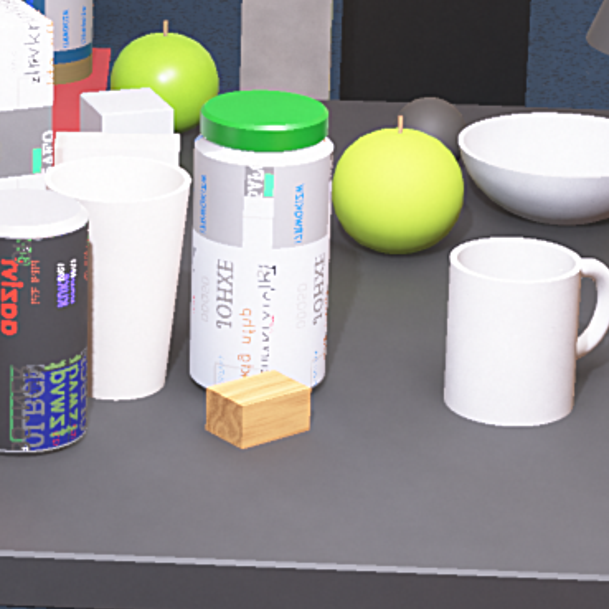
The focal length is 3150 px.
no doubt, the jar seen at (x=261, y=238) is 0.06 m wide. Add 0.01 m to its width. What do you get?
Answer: 0.07 m
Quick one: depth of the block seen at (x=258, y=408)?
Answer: about 1.36 m
